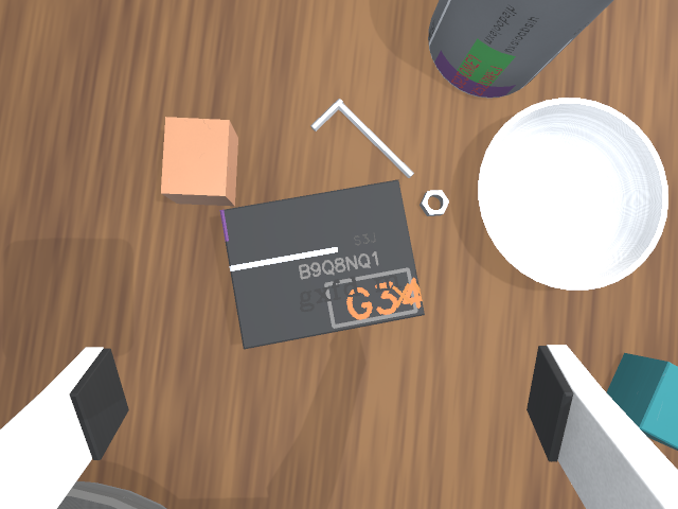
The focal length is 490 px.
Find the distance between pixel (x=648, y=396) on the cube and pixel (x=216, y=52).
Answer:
11 in
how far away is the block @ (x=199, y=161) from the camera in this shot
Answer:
9.2 in
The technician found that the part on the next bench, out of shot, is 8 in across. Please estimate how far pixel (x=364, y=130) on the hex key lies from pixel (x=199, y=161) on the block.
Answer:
3.5 in
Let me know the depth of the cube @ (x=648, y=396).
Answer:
9.1 in
